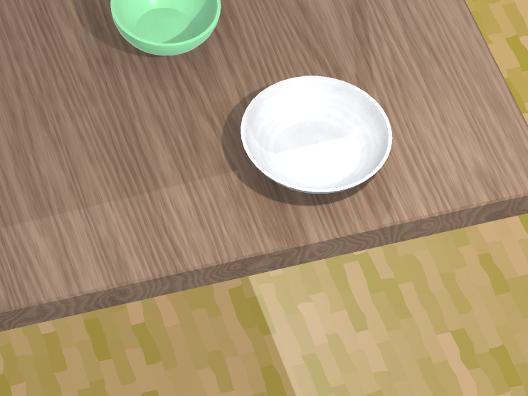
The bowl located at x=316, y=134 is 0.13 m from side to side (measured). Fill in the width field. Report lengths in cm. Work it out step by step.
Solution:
Real span = 13.0 cm (your figure)
Answer: 13.0 cm
